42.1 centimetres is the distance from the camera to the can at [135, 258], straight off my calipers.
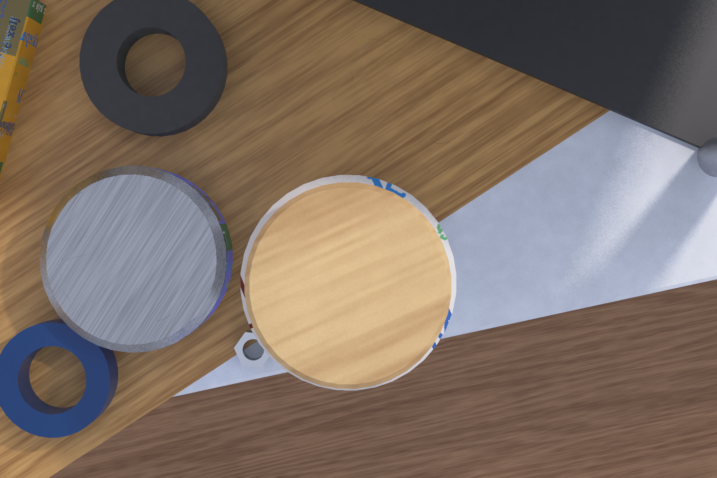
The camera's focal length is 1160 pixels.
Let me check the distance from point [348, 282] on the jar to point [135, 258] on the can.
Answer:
Approx. 11.1 centimetres
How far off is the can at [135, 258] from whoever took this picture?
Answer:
42.1 centimetres
